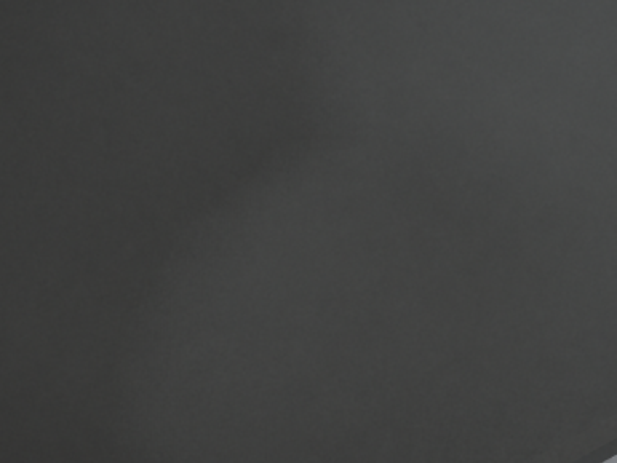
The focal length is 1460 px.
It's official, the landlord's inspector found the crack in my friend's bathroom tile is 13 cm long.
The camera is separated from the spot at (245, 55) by 28.4 cm.
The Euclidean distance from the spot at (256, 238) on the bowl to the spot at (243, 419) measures 4.5 cm.
